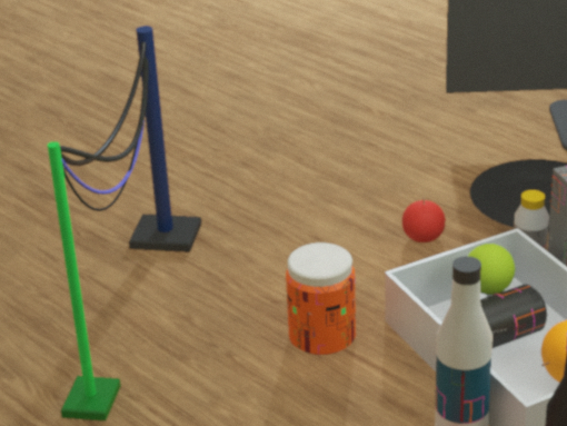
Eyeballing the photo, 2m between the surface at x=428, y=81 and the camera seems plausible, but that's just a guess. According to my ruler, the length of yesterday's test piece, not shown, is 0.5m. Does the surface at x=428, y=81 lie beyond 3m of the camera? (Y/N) N
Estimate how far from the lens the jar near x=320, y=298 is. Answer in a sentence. The depth is 1.6m.
